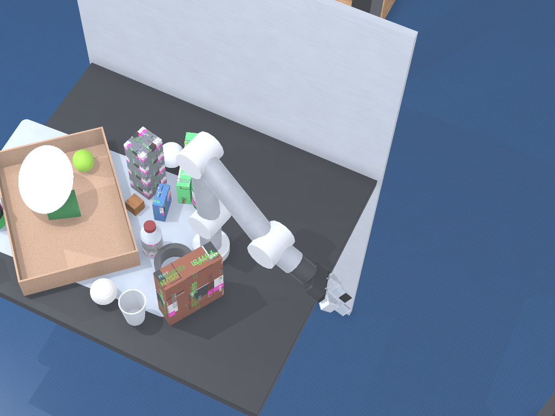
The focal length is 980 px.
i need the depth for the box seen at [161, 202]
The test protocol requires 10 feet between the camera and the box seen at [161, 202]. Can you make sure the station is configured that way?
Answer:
8 feet
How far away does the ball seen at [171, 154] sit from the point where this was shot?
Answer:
9 feet
